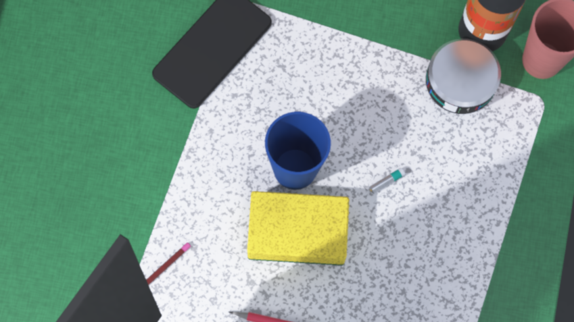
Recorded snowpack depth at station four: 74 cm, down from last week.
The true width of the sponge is 8 cm.
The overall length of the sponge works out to 11 cm.
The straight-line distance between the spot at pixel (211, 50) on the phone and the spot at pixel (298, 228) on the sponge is 25 cm.
